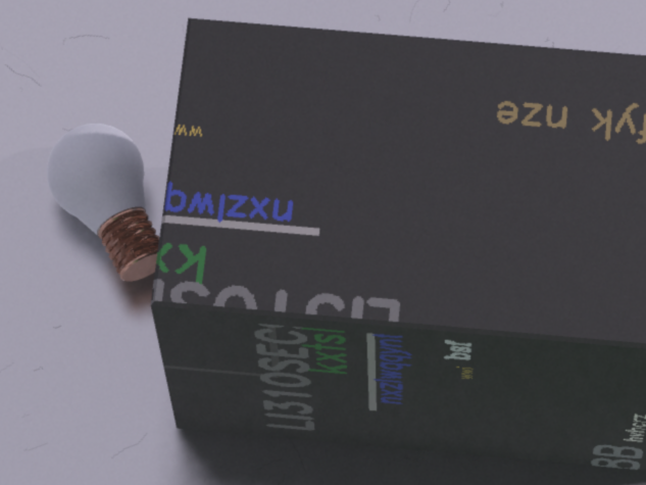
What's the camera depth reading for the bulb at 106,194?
68.6 centimeters.
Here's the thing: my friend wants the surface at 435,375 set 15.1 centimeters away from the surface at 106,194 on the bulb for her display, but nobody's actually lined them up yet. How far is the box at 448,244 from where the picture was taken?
61.6 centimeters.
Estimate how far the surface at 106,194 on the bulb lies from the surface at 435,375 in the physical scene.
9.4 centimeters.
